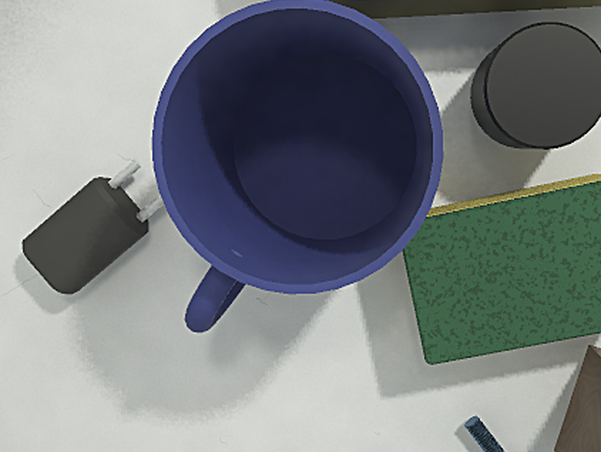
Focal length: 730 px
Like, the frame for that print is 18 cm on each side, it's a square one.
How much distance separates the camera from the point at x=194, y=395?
35.1 cm
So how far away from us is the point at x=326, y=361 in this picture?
34.1 cm
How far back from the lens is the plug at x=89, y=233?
32.2 cm
